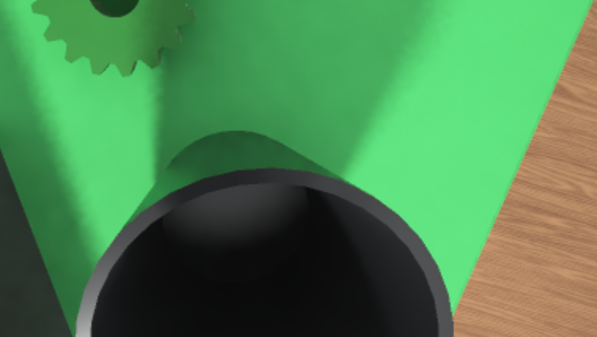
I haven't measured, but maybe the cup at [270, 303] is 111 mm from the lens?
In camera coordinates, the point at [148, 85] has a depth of 243 mm.
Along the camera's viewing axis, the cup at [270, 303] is 242 mm out.
